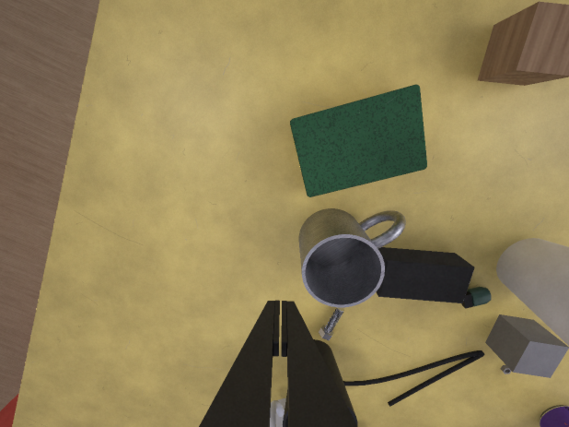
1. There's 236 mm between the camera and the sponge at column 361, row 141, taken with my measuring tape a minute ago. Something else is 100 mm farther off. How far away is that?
336 mm
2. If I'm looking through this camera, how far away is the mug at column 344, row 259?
304 mm
